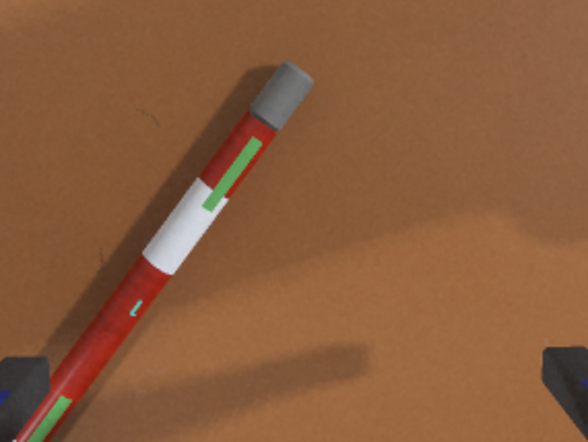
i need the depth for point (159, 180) Approximately 18.6 cm
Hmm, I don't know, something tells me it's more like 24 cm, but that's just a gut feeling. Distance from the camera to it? Approximately 18.6 cm
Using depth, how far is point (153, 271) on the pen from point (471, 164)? Approximately 7.7 cm
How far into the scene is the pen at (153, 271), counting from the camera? Approximately 18 cm
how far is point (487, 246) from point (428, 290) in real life Approximately 1.7 cm
